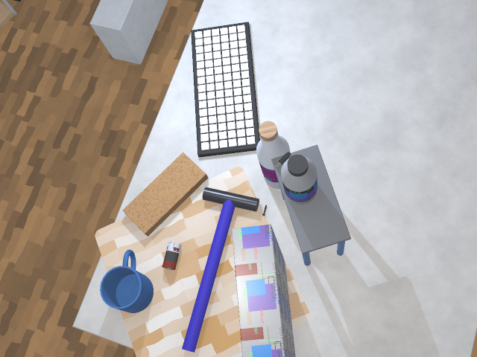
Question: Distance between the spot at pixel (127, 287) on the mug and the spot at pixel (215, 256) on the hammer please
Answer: roughly 0.186 metres

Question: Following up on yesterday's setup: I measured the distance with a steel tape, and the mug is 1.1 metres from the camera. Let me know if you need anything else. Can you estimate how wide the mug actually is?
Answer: roughly 0.098 metres

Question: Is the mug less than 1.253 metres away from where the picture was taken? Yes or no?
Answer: yes

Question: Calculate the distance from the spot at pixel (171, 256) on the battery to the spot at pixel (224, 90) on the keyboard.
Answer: roughly 0.358 metres

